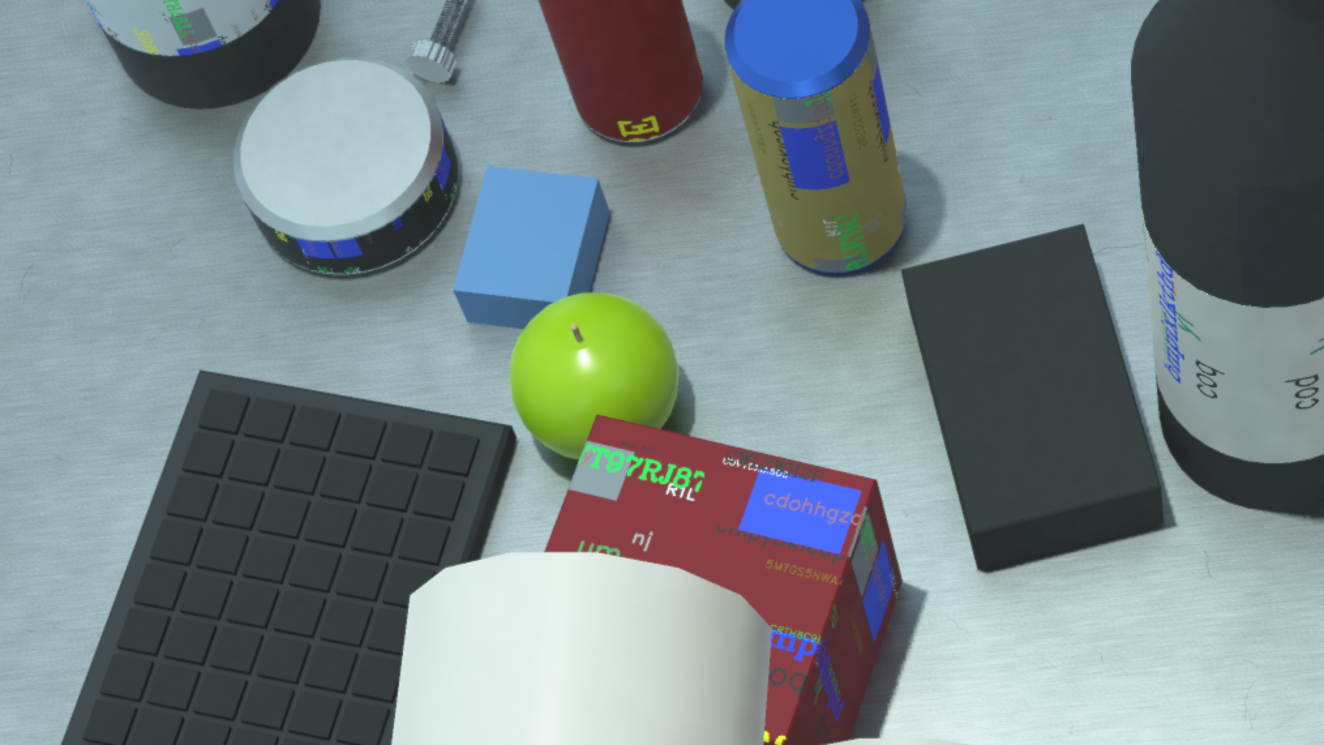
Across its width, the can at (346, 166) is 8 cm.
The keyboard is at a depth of 122 cm.
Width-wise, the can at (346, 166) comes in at 8 cm.
